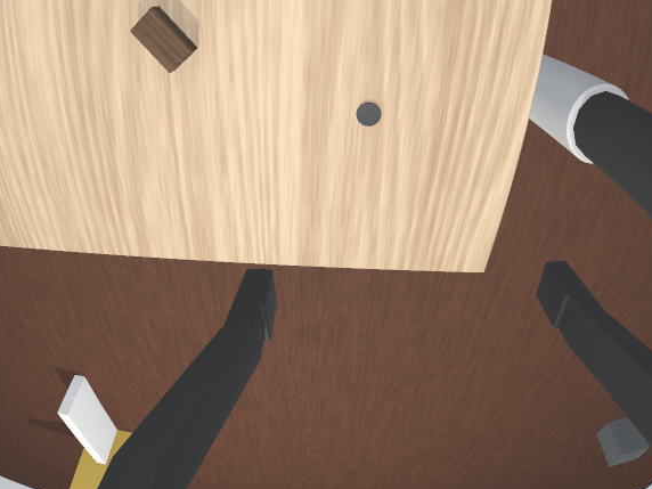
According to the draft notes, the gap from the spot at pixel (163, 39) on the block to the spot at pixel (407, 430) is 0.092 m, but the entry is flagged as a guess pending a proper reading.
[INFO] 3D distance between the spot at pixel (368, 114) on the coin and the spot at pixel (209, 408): 0.326 m
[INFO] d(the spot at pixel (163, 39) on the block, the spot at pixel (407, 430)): 2.185 m
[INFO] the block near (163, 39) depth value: 0.309 m
